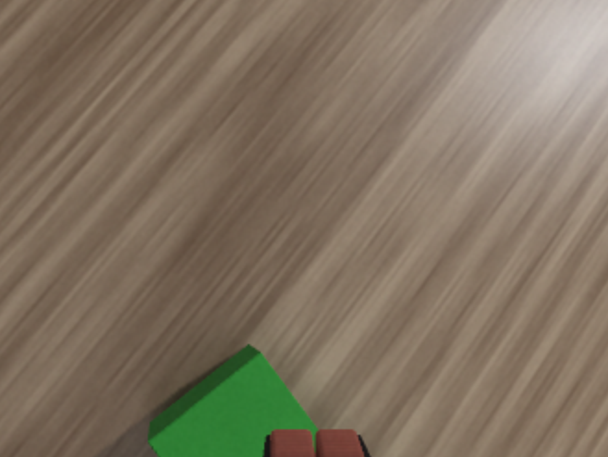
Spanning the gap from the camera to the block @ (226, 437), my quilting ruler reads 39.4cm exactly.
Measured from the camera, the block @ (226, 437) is 39.4cm away.
